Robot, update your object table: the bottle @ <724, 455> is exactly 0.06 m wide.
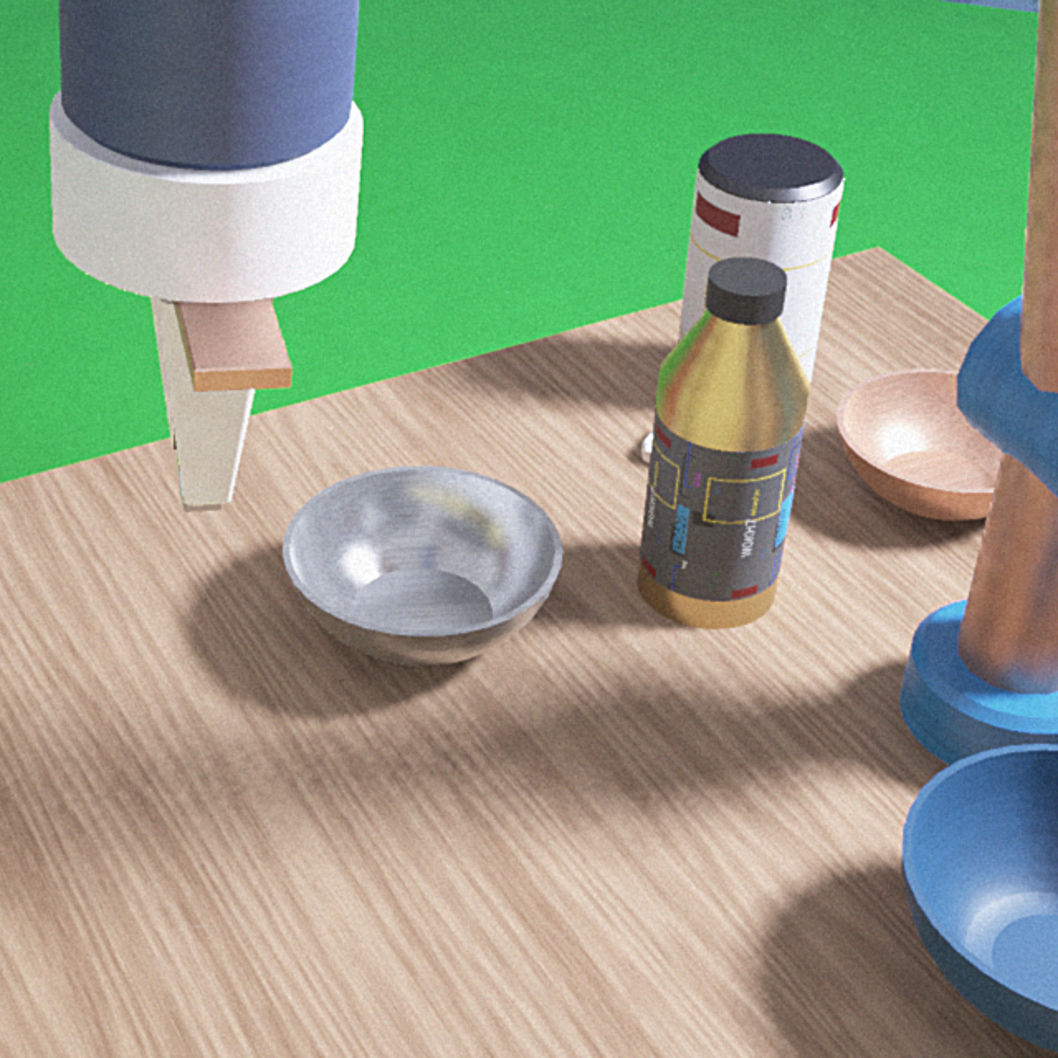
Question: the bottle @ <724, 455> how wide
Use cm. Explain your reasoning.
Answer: Actual size ≈ 6.0 cm (from the question)
No estimate is needed, so the answer is 6.0 cm.
